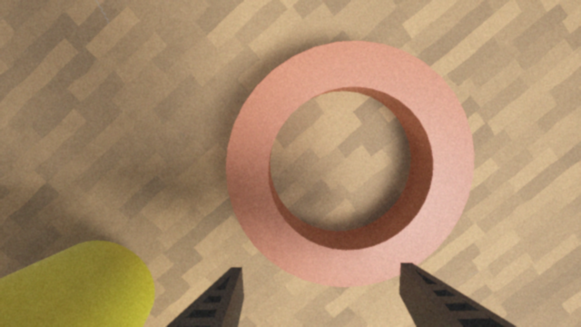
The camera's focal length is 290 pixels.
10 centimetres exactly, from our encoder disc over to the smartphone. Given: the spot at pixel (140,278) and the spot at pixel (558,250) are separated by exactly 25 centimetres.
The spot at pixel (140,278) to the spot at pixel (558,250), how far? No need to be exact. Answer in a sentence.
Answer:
It comes to 25 centimetres.
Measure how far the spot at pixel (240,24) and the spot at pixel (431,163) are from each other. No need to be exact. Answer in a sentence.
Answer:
It comes to 12 centimetres.
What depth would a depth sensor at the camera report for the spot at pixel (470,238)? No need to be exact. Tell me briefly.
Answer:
Depth: 18 centimetres.
